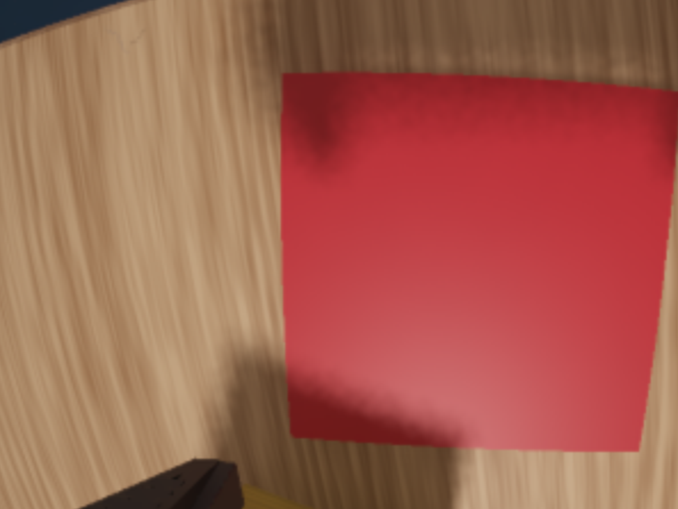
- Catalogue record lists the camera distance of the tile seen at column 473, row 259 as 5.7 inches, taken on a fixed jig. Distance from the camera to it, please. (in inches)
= 5.7
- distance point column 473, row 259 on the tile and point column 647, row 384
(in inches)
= 2.1
